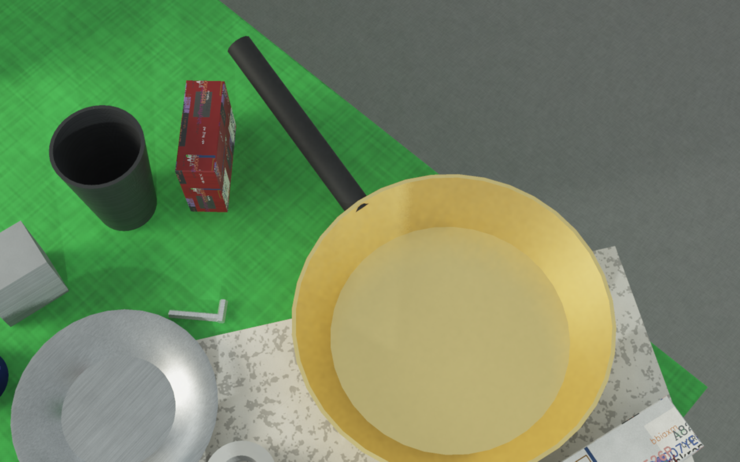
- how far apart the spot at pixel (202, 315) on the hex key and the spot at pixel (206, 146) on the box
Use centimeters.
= 13.3
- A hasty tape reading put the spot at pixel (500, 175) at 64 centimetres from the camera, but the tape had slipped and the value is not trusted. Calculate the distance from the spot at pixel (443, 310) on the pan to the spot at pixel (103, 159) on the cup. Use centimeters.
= 29.9
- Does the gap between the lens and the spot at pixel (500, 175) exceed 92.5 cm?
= Yes.
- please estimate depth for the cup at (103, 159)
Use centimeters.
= 82.3
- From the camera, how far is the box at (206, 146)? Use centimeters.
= 78.6
